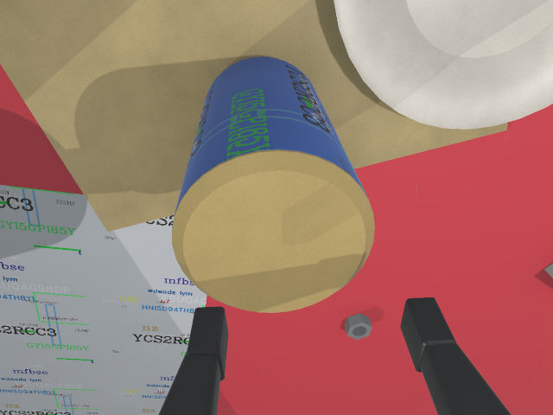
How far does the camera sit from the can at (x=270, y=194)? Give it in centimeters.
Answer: 11.2 cm
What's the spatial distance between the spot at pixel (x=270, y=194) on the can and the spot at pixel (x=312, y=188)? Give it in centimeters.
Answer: 1.2 cm
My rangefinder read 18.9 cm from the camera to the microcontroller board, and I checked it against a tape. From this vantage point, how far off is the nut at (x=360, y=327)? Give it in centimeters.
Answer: 33.7 cm
